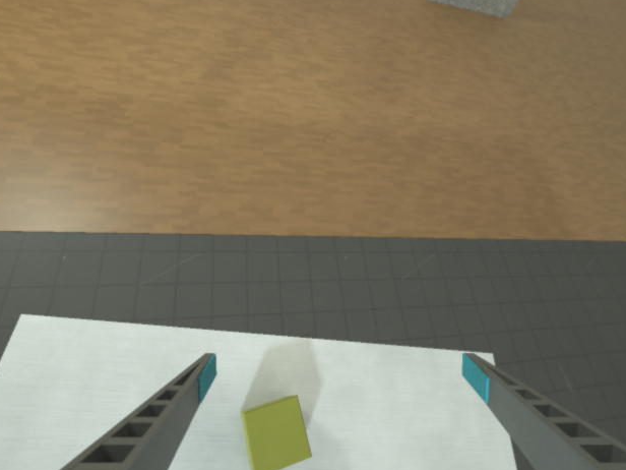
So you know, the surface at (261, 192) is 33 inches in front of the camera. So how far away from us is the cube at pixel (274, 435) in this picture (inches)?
The range from the camera to the cube at pixel (274, 435) is 6.3 inches.
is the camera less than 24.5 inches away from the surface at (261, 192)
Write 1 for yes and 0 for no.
0
